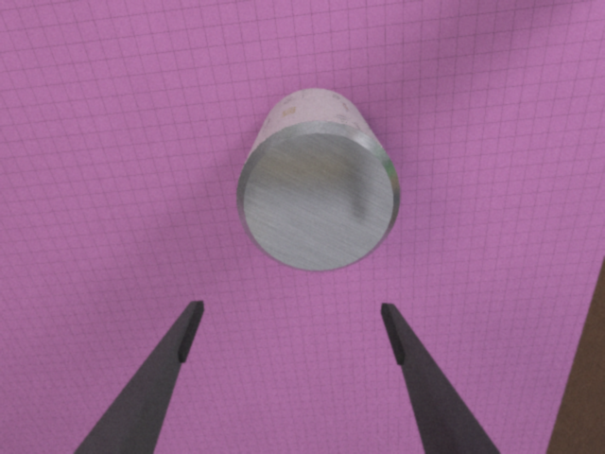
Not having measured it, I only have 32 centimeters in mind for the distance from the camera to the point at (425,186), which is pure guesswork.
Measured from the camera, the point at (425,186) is 27.9 centimeters away.
